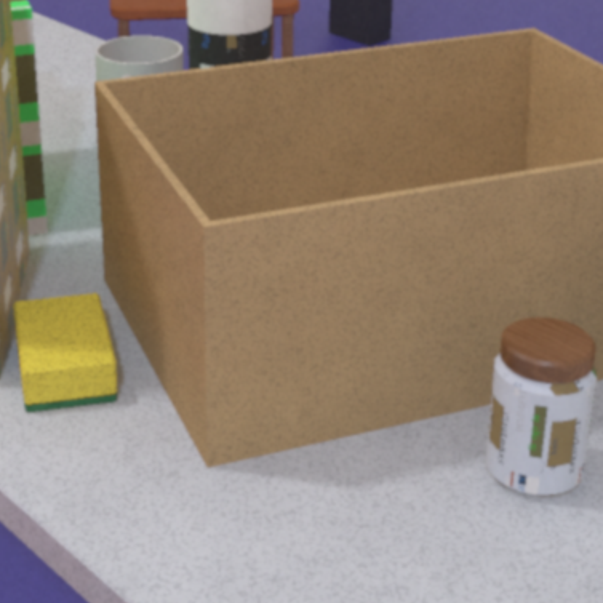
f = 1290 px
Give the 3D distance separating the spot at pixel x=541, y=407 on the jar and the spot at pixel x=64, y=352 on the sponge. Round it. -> 32cm
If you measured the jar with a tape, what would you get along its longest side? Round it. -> 11cm
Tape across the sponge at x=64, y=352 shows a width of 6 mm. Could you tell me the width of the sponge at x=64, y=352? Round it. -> About 6cm, going by the photo. Is 6 mm a typo?
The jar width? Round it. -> 6cm
